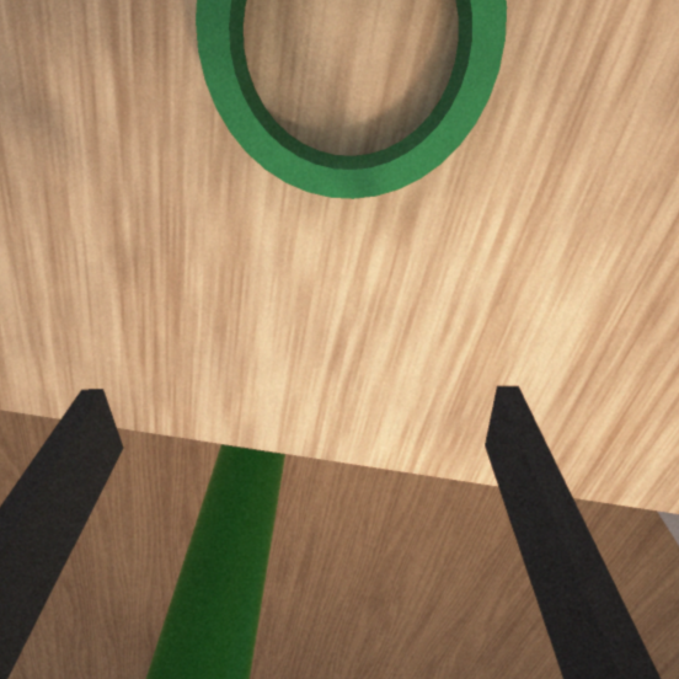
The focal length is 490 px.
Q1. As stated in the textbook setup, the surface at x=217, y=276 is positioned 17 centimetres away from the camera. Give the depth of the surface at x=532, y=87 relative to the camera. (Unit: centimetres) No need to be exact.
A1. About 14 centimetres

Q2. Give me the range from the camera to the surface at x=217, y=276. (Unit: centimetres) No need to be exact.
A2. 17 centimetres

